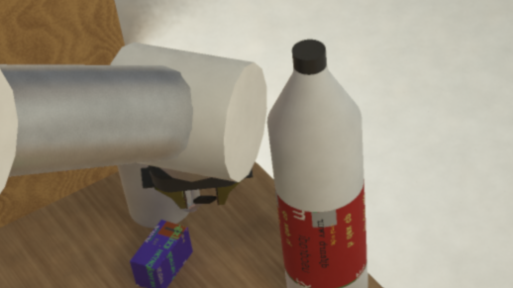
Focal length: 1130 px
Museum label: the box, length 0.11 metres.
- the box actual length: 0.11 metres
